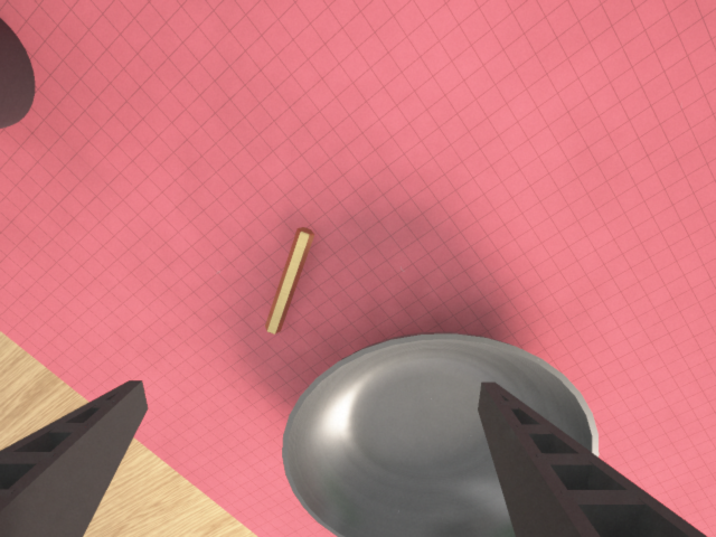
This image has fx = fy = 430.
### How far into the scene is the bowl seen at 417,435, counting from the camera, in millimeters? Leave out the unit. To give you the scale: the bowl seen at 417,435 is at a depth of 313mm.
313

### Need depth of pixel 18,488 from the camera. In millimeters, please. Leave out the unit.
82

